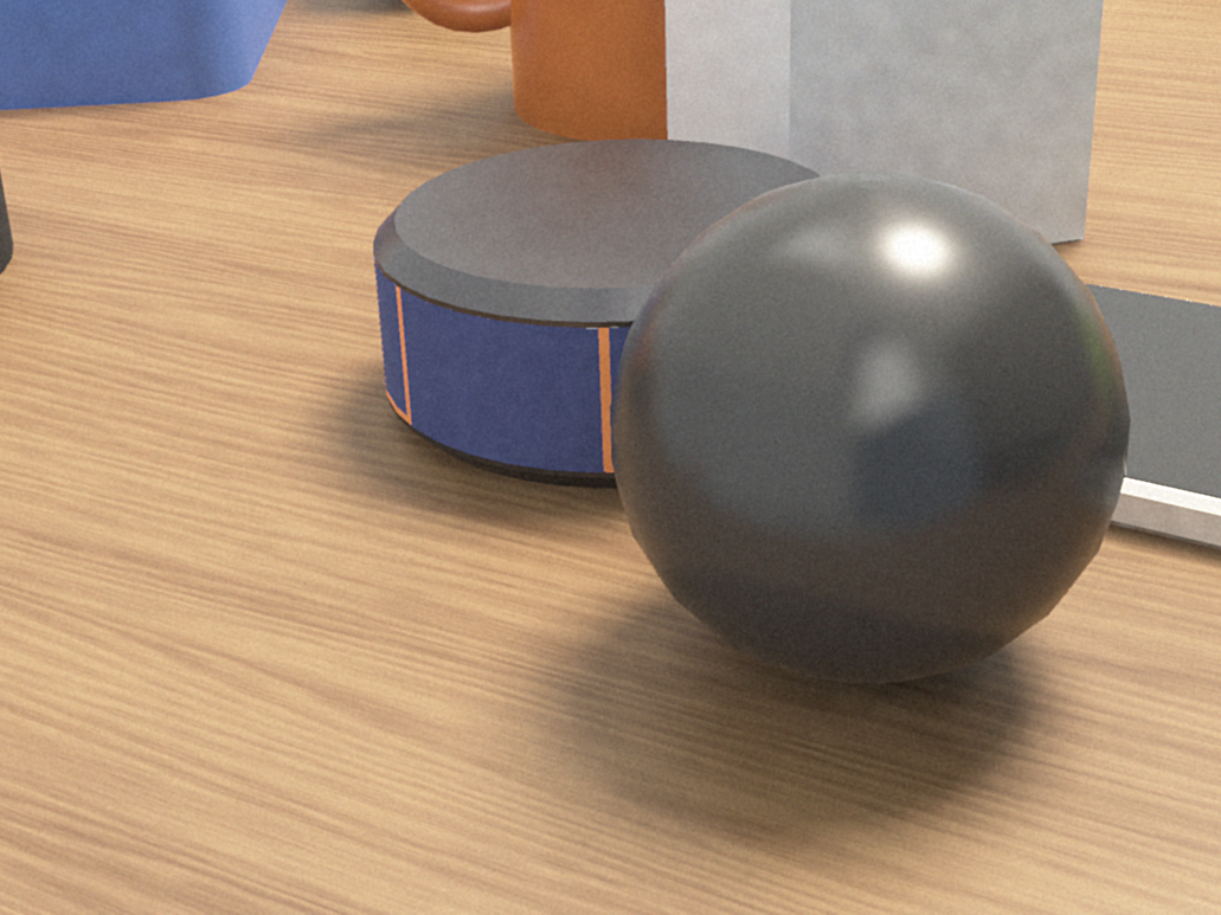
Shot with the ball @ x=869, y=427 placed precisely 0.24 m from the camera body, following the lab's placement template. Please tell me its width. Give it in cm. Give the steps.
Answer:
Depth = 24.0 cm (your figure)
Opposite edges: (618, 490), (1120, 365)
Size in the image = √((1120 - 618)² + (490 - 365)²) = 517 px
Focal length ≈ 1910 px
Actual size = depth · size in the image / focal length = 24.0 · 517 / 1910 = 6.5 cm
